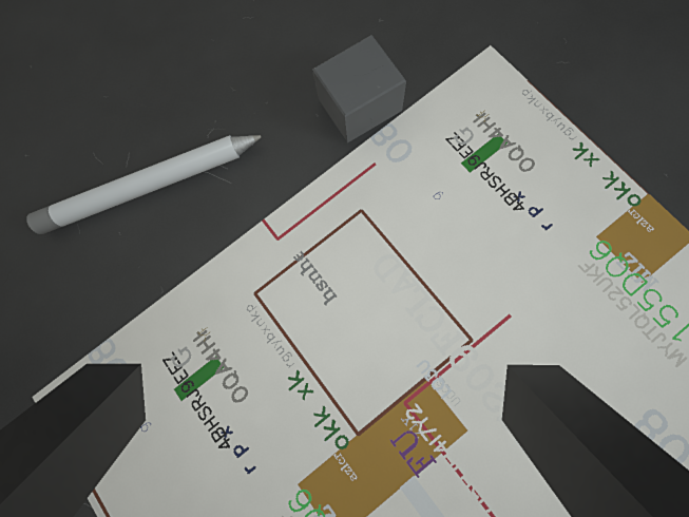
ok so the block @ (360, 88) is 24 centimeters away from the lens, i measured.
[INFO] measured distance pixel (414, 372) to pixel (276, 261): 11 centimeters.
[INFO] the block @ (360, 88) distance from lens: 24 centimeters.
